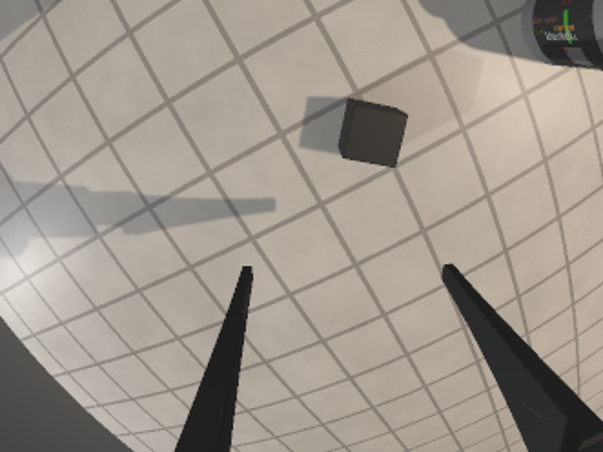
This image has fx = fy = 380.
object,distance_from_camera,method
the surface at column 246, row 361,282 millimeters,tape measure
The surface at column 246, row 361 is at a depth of 282 millimeters.
